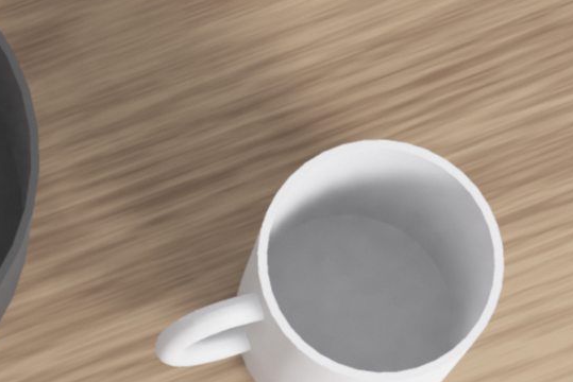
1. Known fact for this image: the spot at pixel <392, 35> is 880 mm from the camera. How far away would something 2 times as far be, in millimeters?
1760 mm
